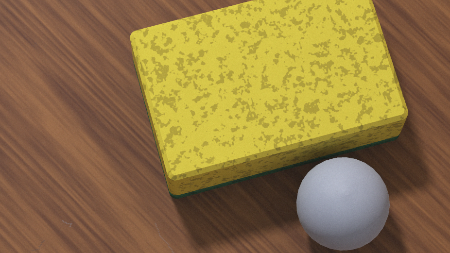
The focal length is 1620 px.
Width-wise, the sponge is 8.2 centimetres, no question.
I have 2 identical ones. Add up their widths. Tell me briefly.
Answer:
That comes to 16.4 centimetres.
